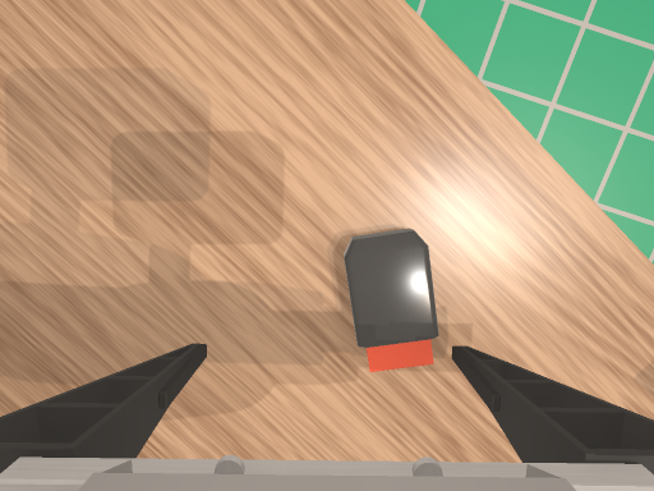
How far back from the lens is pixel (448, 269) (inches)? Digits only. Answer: 5.2
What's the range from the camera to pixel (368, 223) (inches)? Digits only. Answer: 5.2
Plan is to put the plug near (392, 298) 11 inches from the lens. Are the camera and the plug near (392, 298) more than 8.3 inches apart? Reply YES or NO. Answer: NO
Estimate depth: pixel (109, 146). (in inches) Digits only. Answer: 5.2
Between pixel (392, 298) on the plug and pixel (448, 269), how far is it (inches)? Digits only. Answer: 1.1
